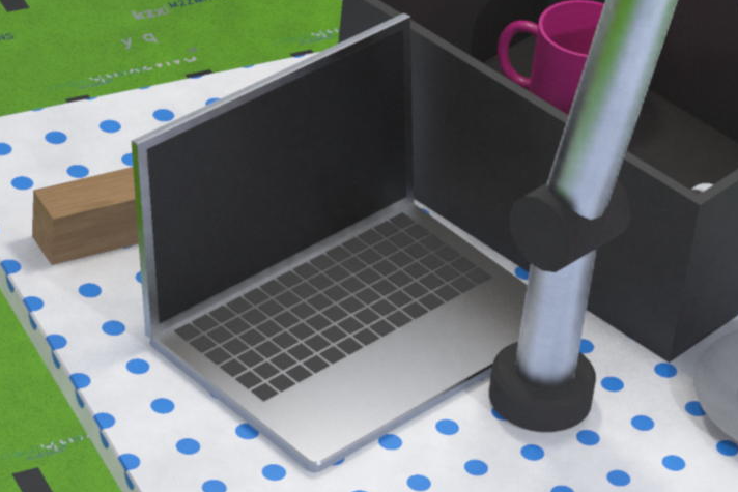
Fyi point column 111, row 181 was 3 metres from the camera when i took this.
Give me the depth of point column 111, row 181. 3 metres
